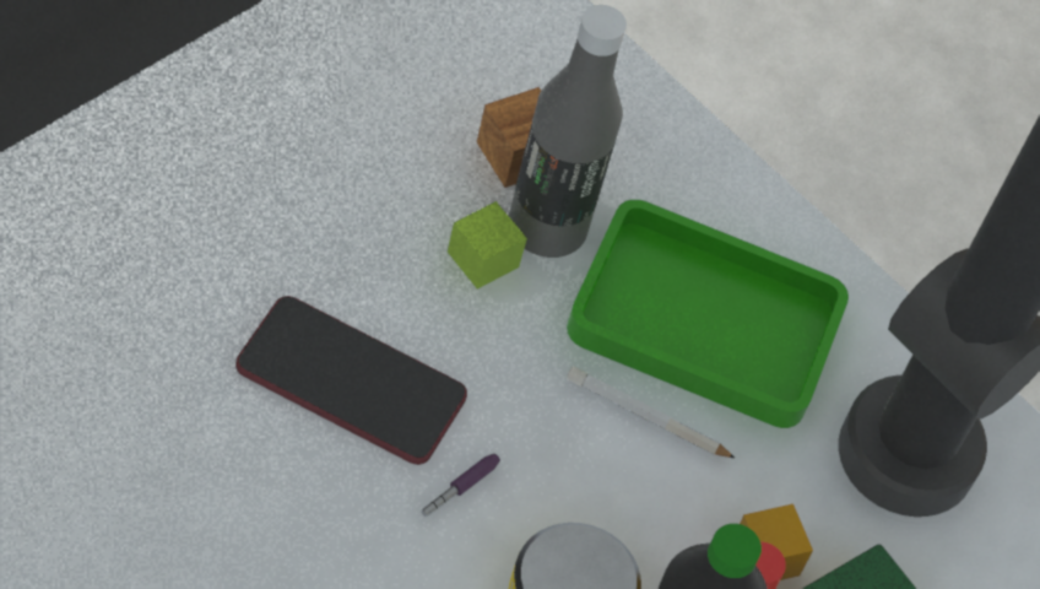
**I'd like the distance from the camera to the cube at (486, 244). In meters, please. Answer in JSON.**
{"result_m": 1.77}

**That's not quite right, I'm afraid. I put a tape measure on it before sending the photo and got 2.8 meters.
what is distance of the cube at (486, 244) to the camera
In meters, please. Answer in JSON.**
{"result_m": 2.8}

